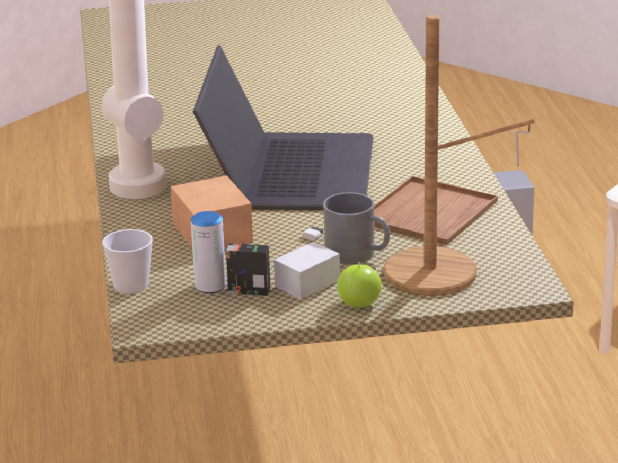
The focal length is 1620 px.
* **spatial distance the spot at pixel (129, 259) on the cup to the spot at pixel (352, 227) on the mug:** 39 cm
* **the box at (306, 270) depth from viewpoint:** 271 cm
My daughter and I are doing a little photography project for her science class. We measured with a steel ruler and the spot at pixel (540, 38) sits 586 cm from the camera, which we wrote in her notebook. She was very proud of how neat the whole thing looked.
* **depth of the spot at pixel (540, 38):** 586 cm
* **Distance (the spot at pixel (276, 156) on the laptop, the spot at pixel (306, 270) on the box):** 56 cm
